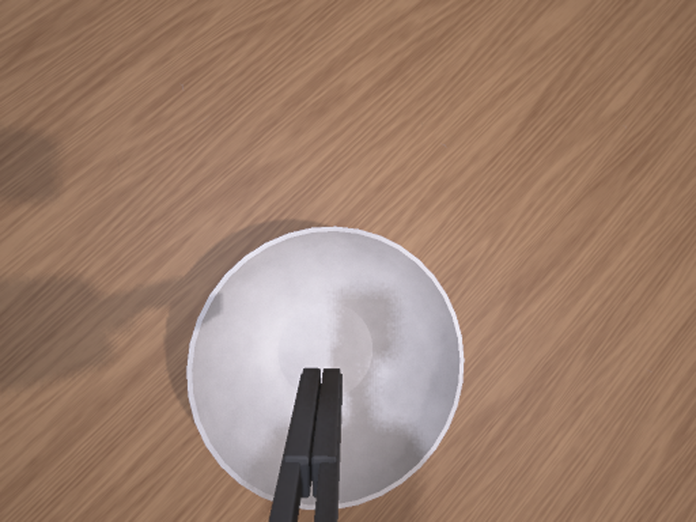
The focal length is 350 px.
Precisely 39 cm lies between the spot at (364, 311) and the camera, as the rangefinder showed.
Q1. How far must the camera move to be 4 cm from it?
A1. 35 cm

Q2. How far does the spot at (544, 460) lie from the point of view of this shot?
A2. 42 cm

